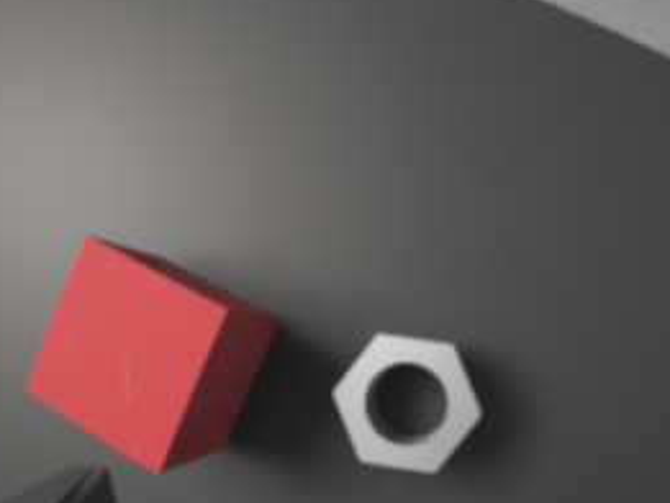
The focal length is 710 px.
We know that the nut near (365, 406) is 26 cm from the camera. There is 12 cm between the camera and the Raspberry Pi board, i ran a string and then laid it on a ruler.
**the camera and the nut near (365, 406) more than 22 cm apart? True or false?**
true

